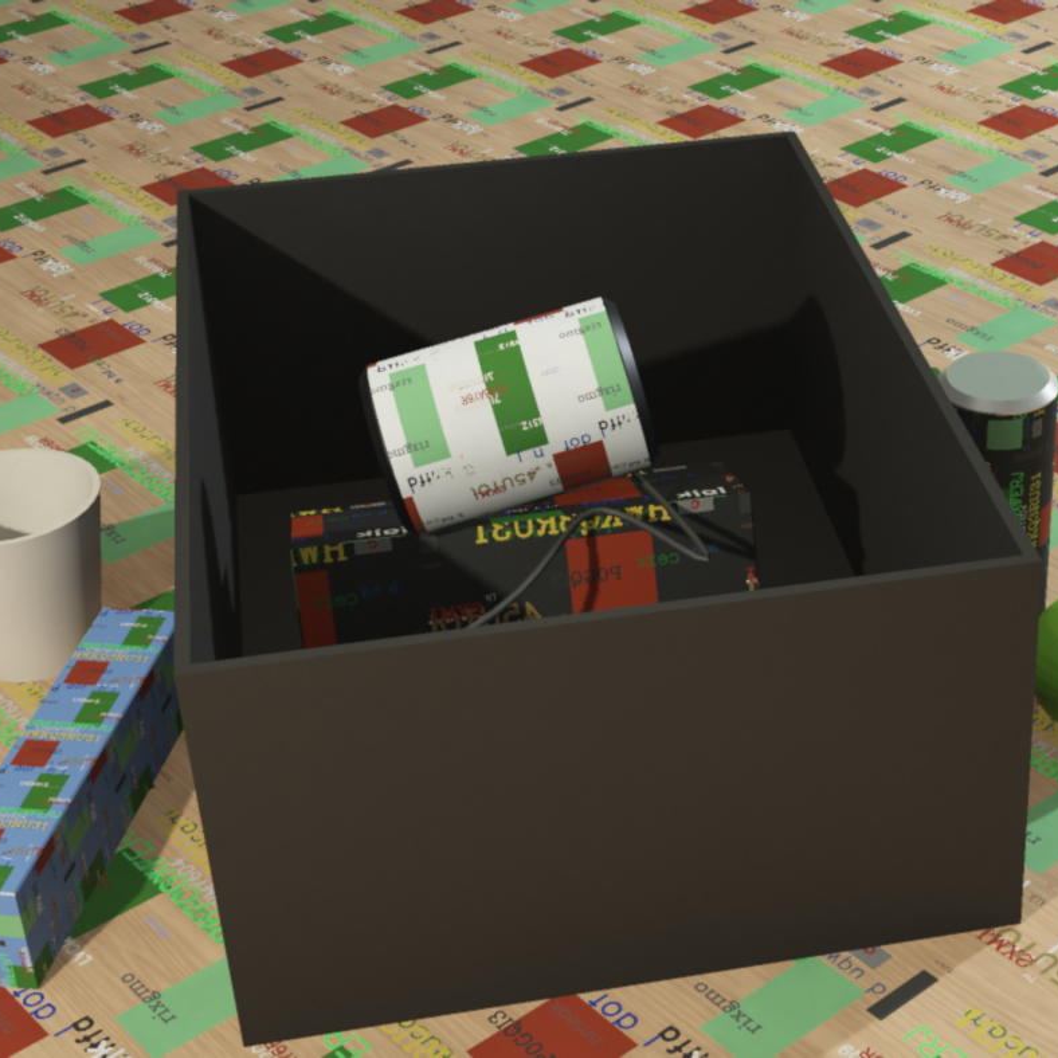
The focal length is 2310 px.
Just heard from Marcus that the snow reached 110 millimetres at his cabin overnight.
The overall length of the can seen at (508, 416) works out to 108 millimetres.
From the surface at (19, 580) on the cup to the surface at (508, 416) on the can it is 249 millimetres.
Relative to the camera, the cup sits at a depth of 1015 millimetres.
